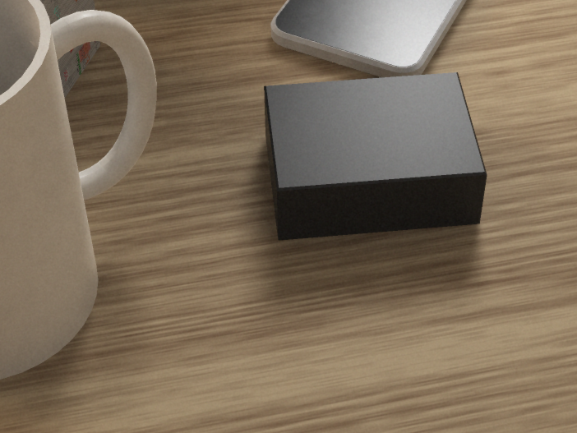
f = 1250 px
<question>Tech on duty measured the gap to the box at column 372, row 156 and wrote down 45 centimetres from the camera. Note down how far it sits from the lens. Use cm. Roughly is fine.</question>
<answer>No need to estimate: it's 45 centimetres.</answer>
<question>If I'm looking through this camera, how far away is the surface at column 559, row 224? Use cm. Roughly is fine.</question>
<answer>46 centimetres.</answer>
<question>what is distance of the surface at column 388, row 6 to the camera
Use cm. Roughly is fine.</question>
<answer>That's 54 centimetres.</answer>
